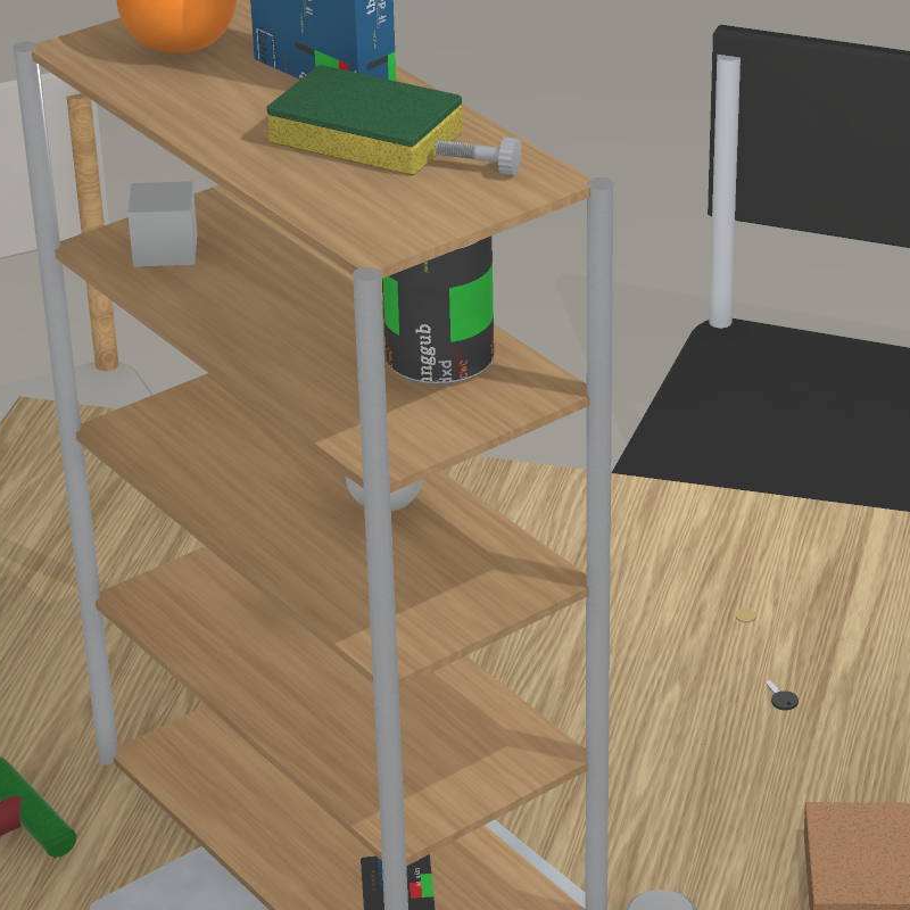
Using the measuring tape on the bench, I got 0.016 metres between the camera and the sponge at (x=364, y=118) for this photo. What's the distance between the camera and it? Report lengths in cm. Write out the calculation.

0.016 metres can't be right, so I'll go by the picture.
Actual span ≈ 11.8 cm
Opposite edges: (275, 100), (451, 138)
Apparent span = √((451 − 275)² + (138 − 100)²) = 180 px
Focal length ≈ 2850 px
Depth = focal length × actual span / apparent span = 2850 × 11.8 / 180 = 186.8 cm
